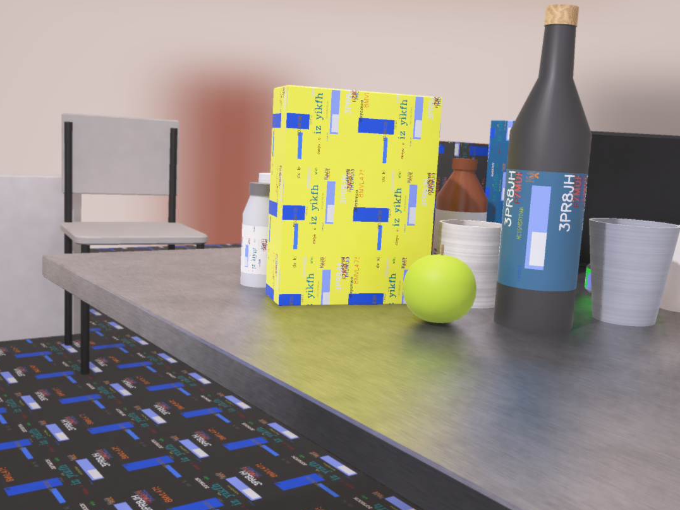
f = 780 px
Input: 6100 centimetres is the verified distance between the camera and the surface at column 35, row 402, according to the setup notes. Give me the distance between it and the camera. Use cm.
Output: 6100 centimetres can't be right. It looks like about 228.7 centimetres.
